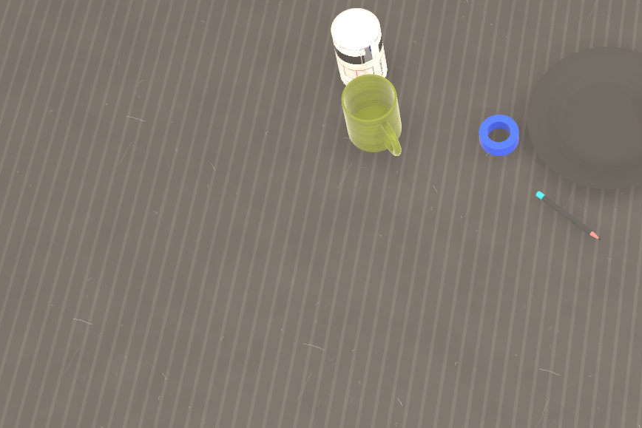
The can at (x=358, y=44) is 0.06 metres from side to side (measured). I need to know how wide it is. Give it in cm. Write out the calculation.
Actual size = 6.0 cm (your figure)
So the width is 6.0 cm.
